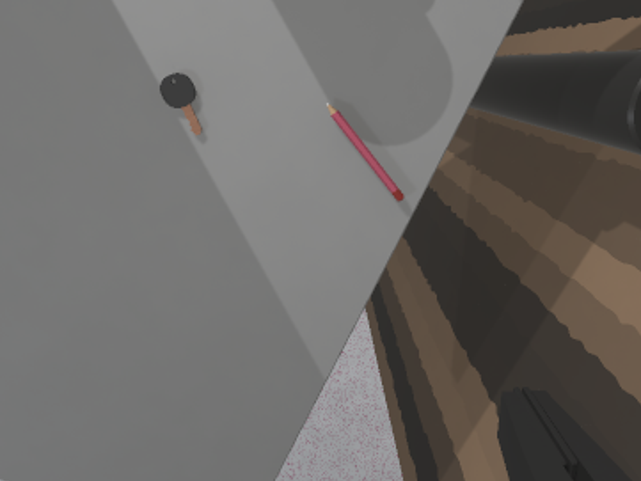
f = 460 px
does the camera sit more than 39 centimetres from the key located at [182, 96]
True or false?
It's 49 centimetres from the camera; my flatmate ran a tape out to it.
true
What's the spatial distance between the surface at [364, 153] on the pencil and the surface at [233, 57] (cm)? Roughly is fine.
Between the surface at [364, 153] on the pencil and the surface at [233, 57], the distance is 18 centimetres.
